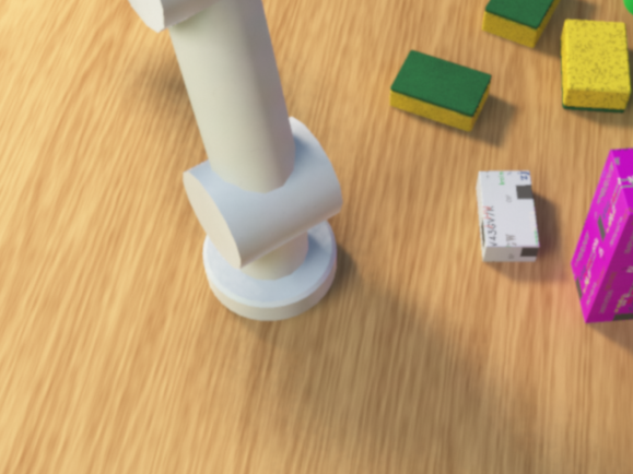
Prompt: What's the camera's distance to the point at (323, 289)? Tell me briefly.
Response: 101.5 centimeters.

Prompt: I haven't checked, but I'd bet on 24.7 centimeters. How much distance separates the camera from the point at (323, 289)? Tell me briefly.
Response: 101.5 centimeters.

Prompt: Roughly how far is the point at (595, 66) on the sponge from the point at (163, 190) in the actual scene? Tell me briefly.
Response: I'd say 49.3 centimeters.

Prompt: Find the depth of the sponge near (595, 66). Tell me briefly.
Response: I'd say 113.6 centimeters.

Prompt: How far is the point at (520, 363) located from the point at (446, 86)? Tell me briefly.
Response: My estimate is 32.5 centimeters.

